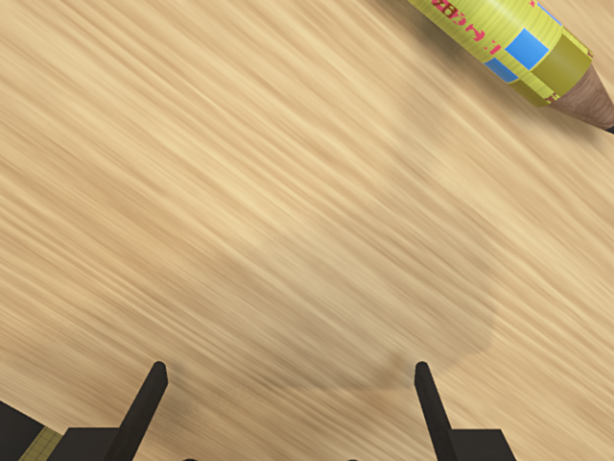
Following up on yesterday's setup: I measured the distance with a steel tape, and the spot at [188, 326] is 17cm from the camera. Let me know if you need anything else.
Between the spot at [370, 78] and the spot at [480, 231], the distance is 6.5cm.
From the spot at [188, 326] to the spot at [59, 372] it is 6cm.
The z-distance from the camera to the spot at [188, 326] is 17cm.
